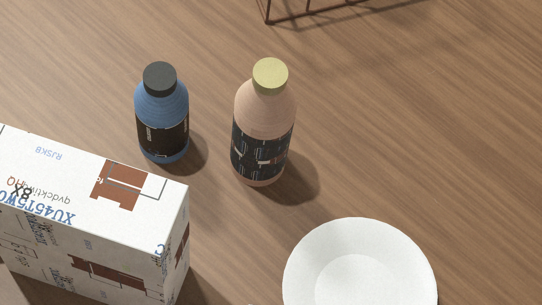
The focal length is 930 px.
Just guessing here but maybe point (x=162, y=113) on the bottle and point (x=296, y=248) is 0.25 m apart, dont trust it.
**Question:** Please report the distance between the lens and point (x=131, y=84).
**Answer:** ~0.966 m

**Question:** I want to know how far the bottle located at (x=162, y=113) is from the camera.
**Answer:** ~0.842 m

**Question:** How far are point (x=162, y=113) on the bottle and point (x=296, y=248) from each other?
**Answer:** ~0.18 m

